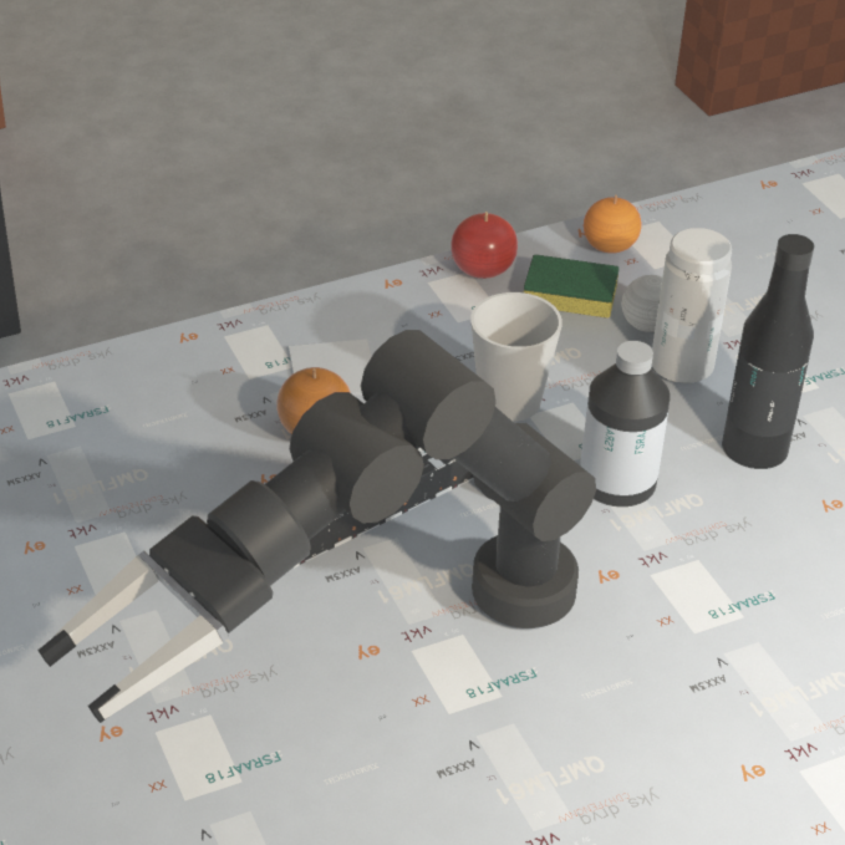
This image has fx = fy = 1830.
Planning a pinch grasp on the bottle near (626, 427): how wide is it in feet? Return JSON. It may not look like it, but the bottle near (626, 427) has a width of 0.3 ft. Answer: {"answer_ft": 0.3}
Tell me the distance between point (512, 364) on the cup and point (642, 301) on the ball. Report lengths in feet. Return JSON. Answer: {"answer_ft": 0.9}
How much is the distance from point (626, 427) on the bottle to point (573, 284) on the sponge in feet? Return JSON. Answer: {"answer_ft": 1.4}
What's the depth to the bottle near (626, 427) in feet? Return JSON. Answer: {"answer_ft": 7.1}
